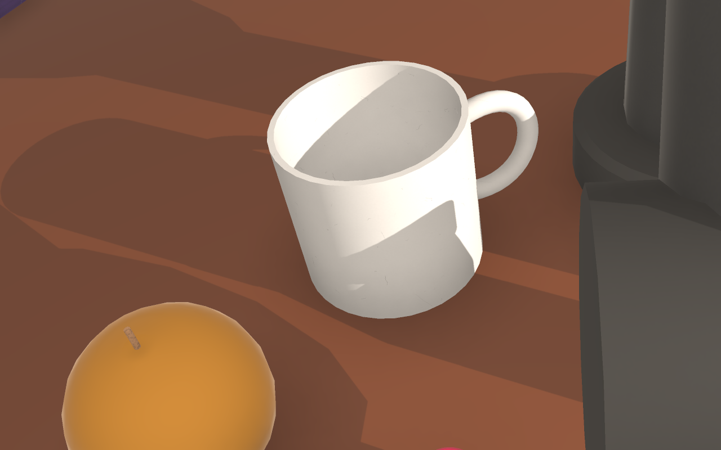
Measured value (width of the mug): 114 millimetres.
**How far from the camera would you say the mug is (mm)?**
369

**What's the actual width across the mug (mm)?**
114

